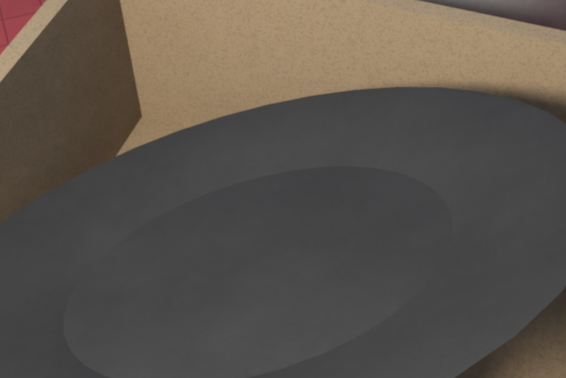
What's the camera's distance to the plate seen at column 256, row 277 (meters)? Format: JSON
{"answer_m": 0.35}
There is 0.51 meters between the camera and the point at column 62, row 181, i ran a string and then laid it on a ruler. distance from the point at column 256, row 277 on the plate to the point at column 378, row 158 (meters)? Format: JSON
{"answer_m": 0.087}
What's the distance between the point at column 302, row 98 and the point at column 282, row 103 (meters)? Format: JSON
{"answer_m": 0.01}
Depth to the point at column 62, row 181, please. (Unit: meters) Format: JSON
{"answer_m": 0.51}
